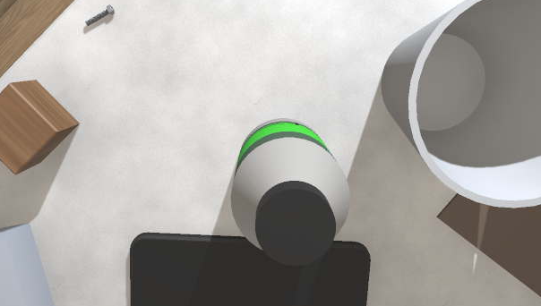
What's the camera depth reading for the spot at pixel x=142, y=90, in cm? 31cm
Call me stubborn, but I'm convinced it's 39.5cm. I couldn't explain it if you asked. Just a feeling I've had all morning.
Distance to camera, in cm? 31cm
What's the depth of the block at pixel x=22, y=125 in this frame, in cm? 27.7cm
